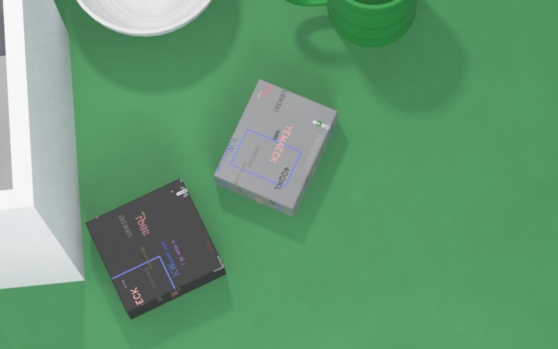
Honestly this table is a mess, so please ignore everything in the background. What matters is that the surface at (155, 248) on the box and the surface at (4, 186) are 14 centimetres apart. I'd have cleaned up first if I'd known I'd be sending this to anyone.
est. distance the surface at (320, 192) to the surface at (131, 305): 18 centimetres
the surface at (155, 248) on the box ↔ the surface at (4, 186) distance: 14 centimetres
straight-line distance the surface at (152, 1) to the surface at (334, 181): 21 centimetres
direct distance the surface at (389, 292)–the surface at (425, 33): 21 centimetres
